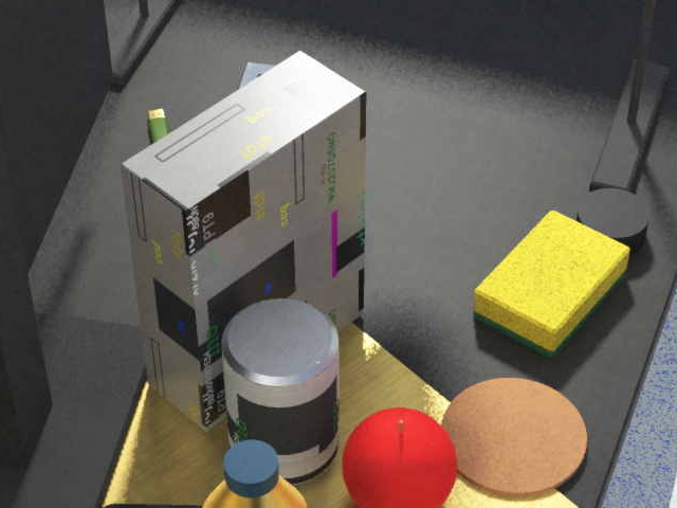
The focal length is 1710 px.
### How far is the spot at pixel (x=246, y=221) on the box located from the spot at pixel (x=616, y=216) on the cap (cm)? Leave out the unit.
34.1

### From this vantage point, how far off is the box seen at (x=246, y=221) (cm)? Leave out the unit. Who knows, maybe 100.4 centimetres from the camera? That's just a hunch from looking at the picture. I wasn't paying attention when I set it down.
106.8

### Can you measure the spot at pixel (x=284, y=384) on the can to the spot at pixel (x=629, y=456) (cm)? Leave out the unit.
100.7

